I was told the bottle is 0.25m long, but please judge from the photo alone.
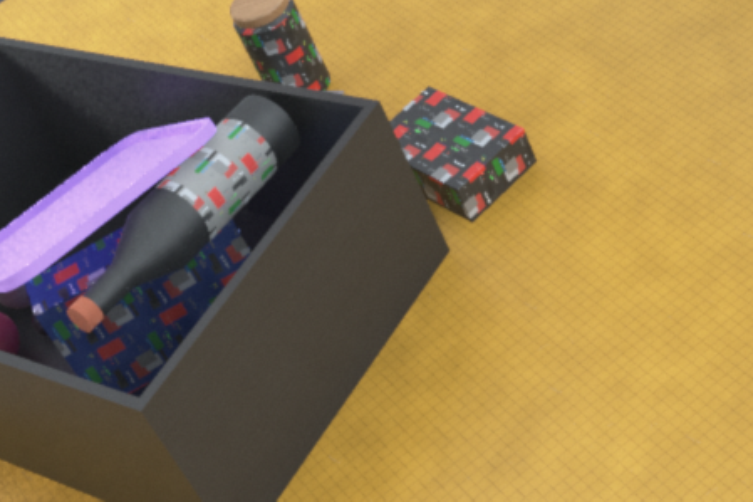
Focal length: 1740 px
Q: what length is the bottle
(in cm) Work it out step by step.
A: Distance ≈ 171.4 cm
Endpoints: (74, 323), (284, 113)
Span in the image = sqrt((284 - 74)^2 + (323 - 113)^2) = 297 px
True span = distance * span in the image / focal length = 171.4 * 297 / 1740 = 29.3 cm
